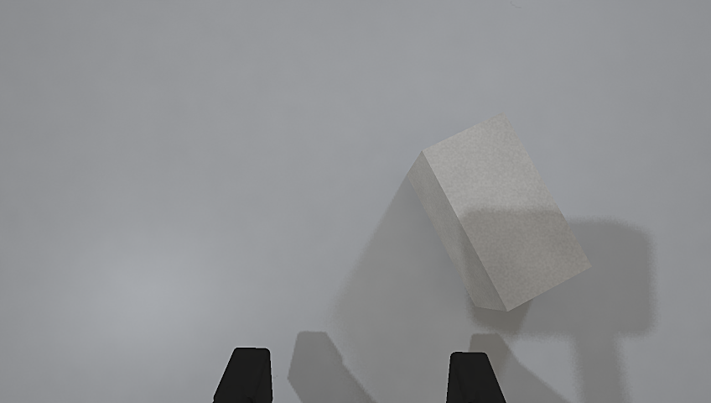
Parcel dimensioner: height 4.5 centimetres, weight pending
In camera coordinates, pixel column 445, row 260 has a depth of 16.5 centimetres.
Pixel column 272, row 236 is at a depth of 16.4 centimetres.
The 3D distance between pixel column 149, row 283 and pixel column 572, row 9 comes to 19.4 centimetres.
